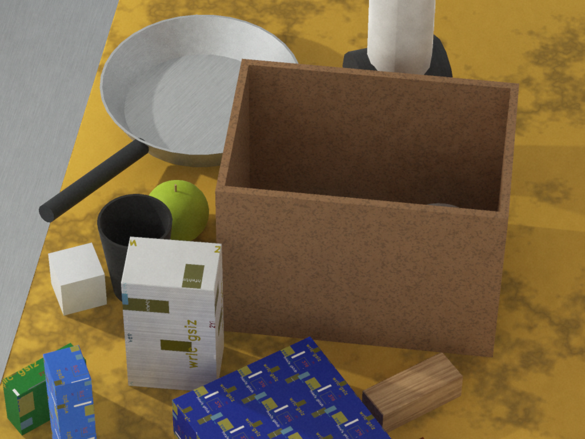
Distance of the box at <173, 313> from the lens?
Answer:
2.35 m.
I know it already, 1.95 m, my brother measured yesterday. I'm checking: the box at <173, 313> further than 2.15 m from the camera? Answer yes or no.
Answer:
No.
